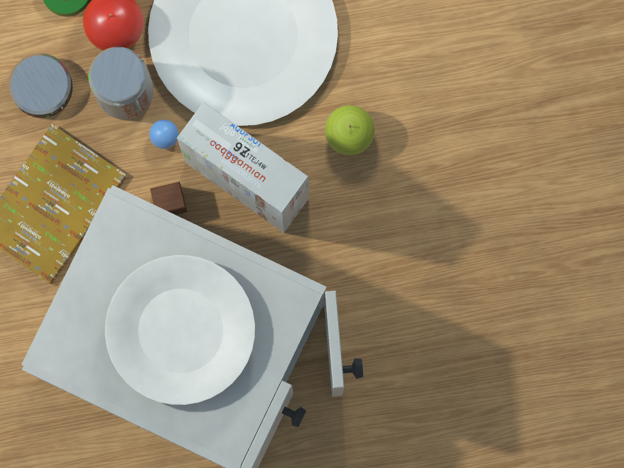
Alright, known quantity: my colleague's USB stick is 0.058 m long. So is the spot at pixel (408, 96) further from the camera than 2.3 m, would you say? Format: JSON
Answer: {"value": true}
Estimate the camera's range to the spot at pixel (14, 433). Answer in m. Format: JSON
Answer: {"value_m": 3.3}
